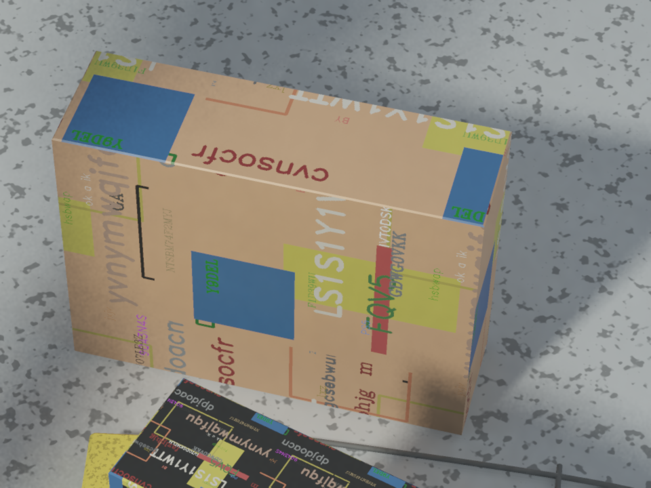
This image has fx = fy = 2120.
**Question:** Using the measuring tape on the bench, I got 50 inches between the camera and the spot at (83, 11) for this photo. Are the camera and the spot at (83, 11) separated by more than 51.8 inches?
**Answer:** no

